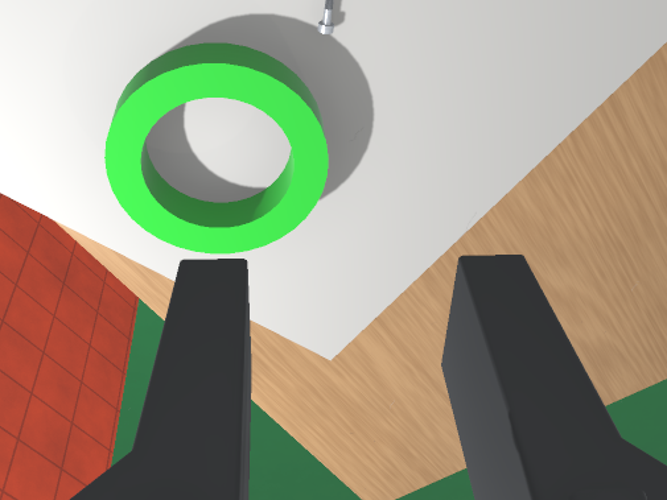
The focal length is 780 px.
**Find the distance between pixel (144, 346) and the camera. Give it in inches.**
70 in

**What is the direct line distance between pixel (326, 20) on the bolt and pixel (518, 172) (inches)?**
5.6 in

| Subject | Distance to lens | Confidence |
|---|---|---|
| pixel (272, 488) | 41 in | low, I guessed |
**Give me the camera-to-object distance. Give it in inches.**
84.4 in

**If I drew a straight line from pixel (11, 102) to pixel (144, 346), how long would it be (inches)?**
57.3 in

